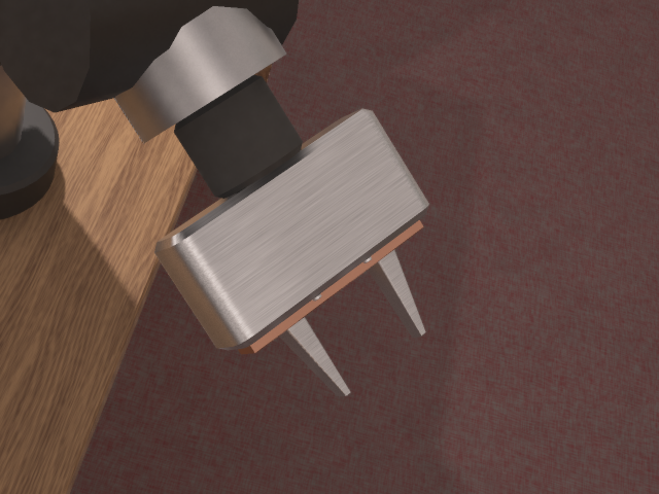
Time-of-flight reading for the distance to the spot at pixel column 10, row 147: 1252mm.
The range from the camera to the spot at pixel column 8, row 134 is 1235mm.
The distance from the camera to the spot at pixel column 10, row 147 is 1252mm.
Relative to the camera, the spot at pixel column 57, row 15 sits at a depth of 740mm.
